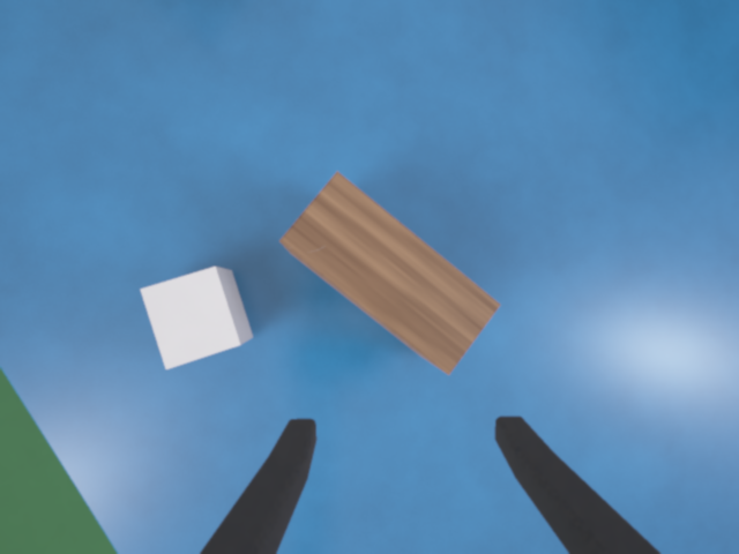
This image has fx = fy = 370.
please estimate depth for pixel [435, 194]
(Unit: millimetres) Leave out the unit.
227
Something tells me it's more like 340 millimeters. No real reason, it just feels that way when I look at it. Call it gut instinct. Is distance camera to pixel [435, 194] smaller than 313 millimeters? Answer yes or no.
yes
